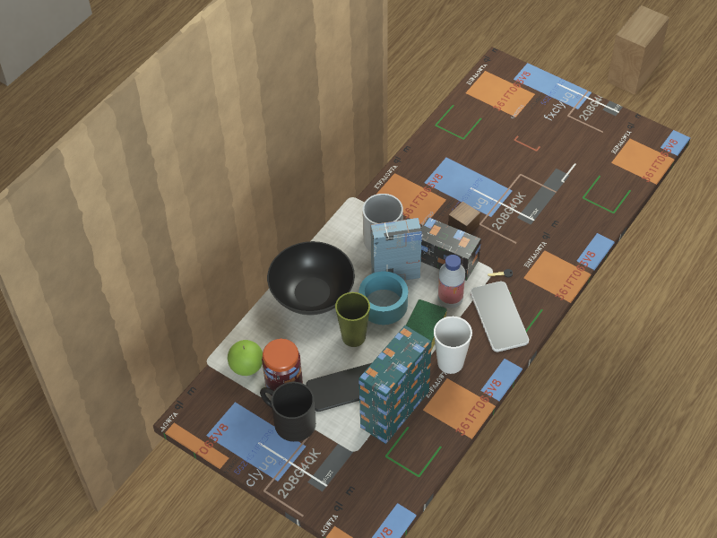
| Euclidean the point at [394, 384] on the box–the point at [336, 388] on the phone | 0.2 m |
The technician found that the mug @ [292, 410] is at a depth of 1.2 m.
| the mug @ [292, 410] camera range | 1.2 m |
